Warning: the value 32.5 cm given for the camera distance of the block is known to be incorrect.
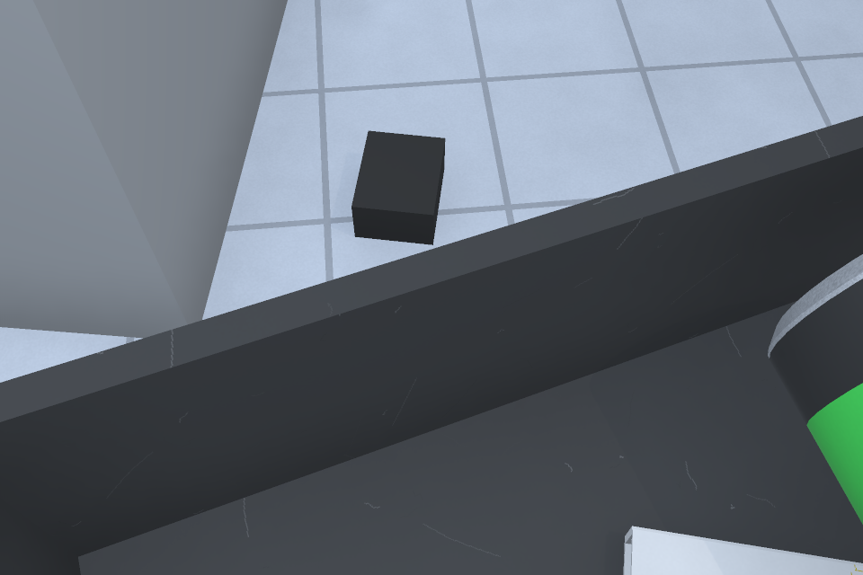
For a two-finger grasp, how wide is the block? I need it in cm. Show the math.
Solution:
Depth ≈ 24.9 cm
Edge pixels: (356, 182), (440, 191)
Size in pixels = sqrt((440 - 356)^2 + (191 - 182)^2) = 84 px
Focal length ≈ 830 px
Real size = depth * size in pixels / focal length = 24.9 * 84 / 830 = 2.5 cm
